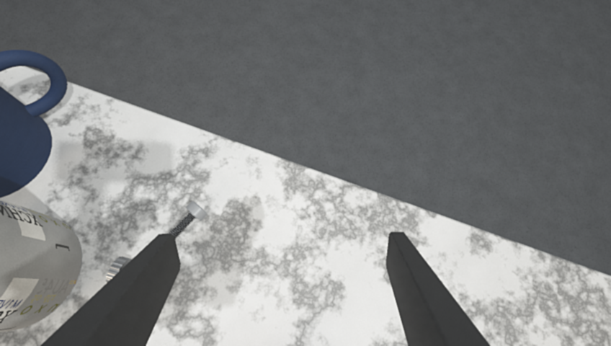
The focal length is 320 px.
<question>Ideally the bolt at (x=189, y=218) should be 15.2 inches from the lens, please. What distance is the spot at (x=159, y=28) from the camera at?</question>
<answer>about 46.5 inches</answer>
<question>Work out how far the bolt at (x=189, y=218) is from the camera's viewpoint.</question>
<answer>about 9.1 inches</answer>
